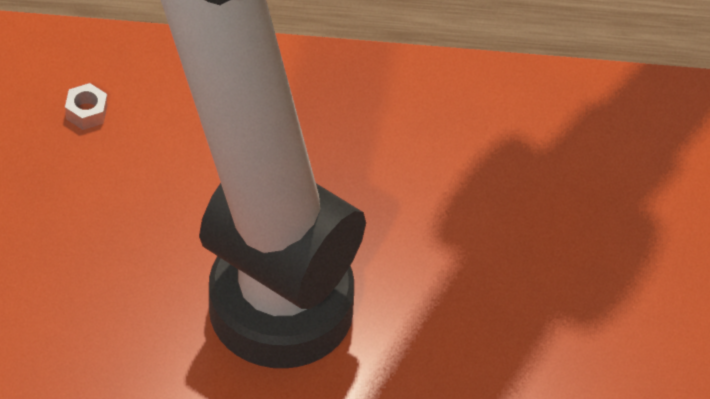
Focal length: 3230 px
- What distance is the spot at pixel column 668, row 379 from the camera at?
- 2.06 m
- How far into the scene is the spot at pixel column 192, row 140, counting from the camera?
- 2.17 m
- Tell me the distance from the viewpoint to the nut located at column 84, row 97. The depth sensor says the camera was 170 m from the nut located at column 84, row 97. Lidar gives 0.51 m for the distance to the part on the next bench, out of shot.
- Roughly 2.18 m. The 170 m figure must have the wrong number or unit.
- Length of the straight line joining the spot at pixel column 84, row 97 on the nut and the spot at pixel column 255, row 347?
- 0.24 m
